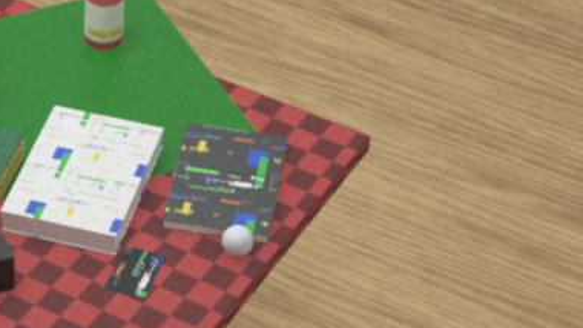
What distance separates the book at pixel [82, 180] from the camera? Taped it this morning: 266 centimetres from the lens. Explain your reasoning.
Depth = 266.0 cm (given)
So the depth is 266.0 cm.
